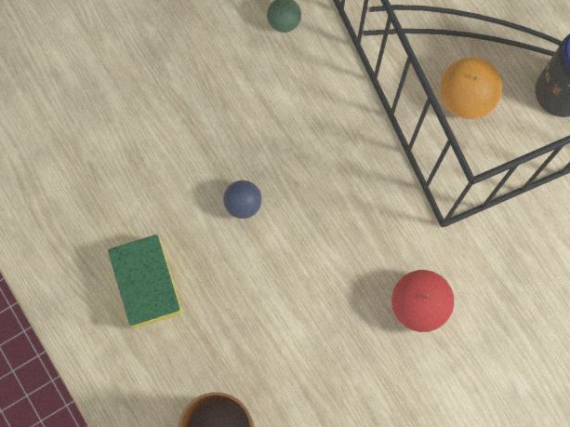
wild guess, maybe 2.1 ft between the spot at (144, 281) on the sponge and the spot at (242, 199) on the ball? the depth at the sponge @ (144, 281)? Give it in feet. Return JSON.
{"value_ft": 4.2}

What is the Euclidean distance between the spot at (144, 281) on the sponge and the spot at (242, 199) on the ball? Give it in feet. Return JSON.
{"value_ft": 0.5}

